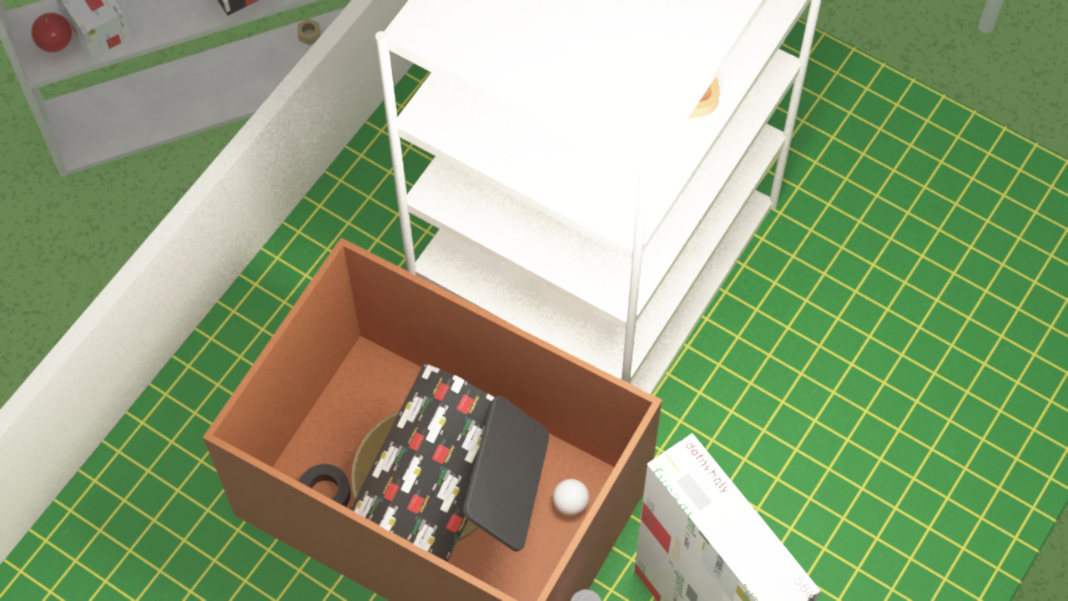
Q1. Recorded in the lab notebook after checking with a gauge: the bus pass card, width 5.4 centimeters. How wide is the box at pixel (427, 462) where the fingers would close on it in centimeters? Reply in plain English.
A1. The box at pixel (427, 462) measures 10 centimeters across.

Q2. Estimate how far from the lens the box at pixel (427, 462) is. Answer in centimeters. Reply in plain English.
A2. The camera is separated from the box at pixel (427, 462) by 196 centimeters.

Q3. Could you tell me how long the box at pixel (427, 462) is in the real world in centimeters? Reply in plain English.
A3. The overall length of the box at pixel (427, 462) works out to 17 centimeters.

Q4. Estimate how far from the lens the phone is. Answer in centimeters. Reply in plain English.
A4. The distance from the camera to the phone is 195 centimeters.

